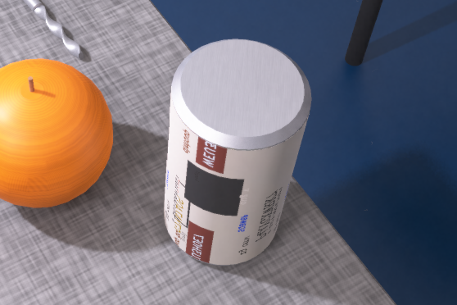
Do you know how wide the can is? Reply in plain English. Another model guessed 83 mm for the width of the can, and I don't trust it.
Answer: Maybe 62 mm.
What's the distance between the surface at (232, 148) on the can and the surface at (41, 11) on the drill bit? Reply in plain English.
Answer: Looks like 244 mm.
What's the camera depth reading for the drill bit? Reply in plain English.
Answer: 589 mm or so.
